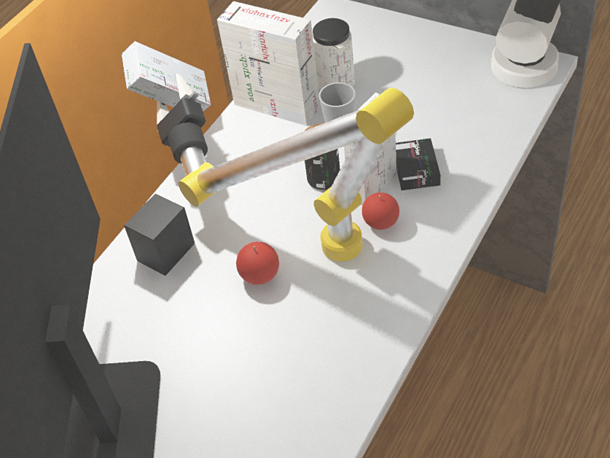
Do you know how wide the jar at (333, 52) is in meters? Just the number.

0.07

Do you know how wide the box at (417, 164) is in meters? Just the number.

0.07

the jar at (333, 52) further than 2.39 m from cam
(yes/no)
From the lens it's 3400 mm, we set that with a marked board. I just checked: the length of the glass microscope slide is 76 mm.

Yes

